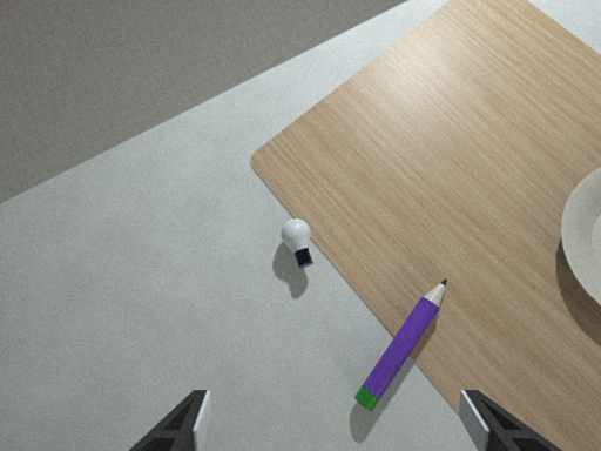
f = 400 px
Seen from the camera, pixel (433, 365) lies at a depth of 32.1 cm.
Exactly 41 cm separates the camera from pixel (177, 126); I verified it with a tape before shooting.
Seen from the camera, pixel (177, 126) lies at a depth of 41 cm.
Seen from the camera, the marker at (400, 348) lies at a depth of 31.1 cm.
